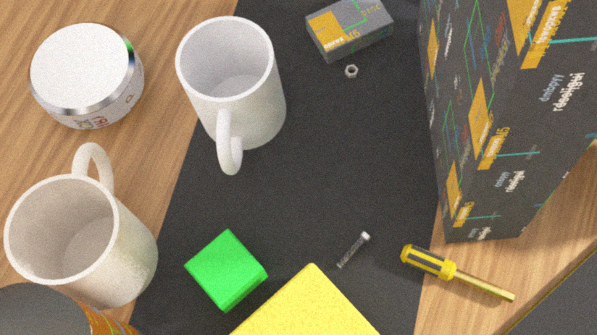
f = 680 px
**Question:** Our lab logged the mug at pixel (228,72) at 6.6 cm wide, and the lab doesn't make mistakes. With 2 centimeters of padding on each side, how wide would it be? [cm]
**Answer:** 10.6 centimeters

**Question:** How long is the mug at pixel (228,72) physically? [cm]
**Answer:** 10.5 centimeters

